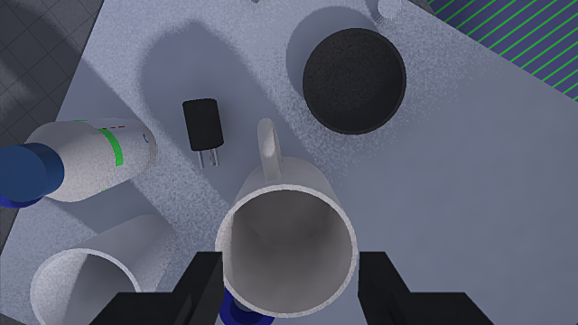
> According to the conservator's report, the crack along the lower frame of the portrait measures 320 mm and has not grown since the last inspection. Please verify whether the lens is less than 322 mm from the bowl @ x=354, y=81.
yes
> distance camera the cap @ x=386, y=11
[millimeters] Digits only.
238
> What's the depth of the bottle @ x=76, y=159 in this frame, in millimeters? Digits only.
181
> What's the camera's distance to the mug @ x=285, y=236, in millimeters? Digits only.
284
